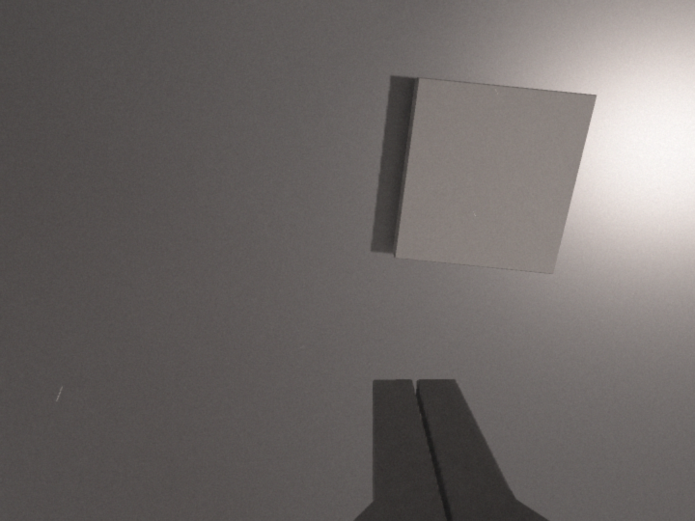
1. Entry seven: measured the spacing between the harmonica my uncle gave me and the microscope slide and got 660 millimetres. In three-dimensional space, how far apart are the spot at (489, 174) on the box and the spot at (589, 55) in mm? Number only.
108
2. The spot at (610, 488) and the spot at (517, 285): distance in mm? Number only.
235
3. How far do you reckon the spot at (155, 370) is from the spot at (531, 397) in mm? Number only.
341
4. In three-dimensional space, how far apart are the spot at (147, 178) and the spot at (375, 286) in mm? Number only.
203
